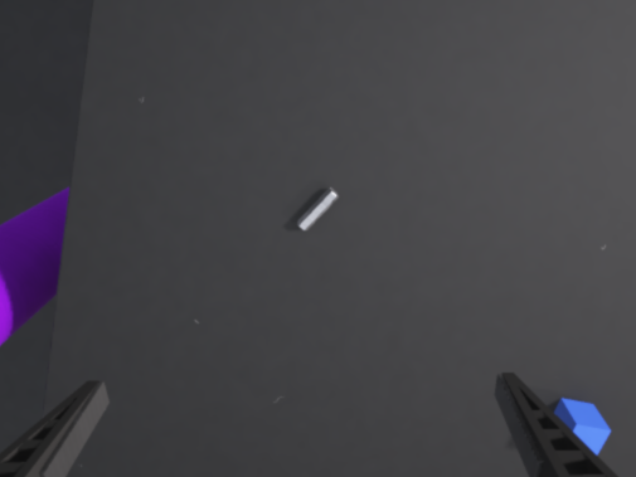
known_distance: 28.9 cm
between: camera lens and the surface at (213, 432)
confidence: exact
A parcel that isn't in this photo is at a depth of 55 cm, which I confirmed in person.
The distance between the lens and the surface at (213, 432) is 28.9 cm.
